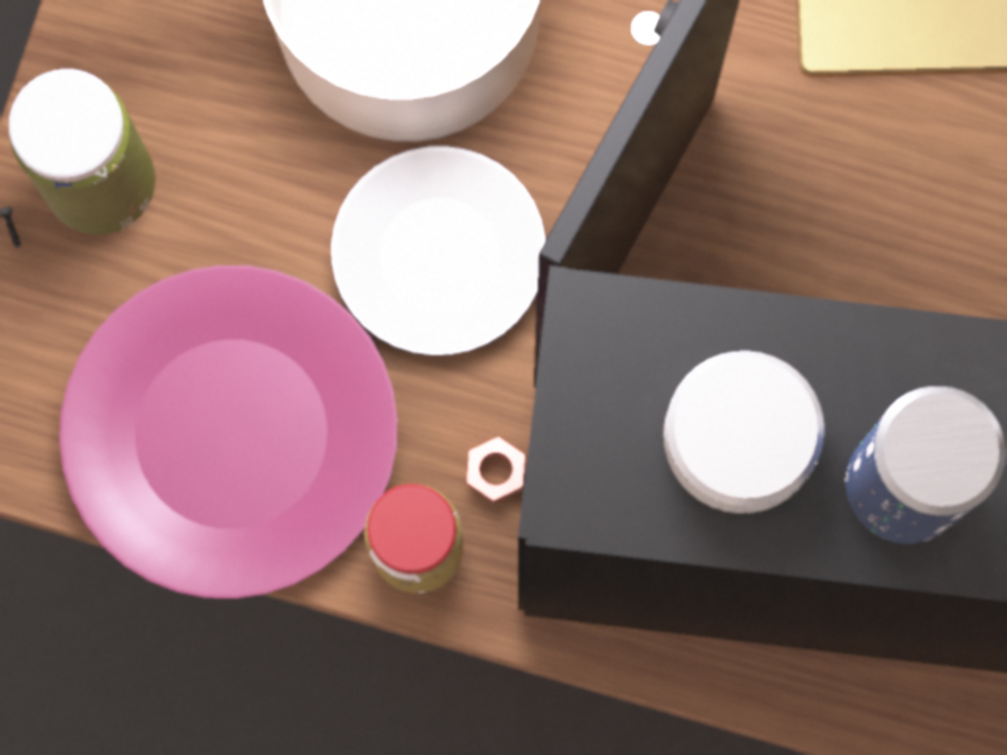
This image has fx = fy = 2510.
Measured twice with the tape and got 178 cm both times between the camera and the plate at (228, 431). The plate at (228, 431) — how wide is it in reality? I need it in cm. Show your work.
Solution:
Depth: about 178.0 cm (as stated)
Endpoints: (60, 431), (395, 431)
Apparent size = 395 - 60 = 335 px
True size = depth * apparent size / focal length = 178.0 * 335 / 2510 = 23.8 cm
